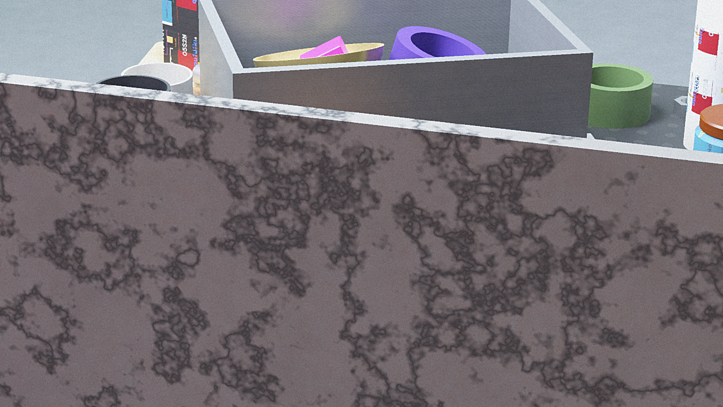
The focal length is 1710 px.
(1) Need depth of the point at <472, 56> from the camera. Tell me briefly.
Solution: I'd estimate 1.77 meters.
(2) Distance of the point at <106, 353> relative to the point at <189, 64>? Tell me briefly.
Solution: It's about 0.83 meters.
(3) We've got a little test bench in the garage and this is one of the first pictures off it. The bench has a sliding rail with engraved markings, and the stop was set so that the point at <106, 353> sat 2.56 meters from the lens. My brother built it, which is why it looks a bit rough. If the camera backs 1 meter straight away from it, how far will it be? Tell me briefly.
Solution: It works out to 3.56 meters.
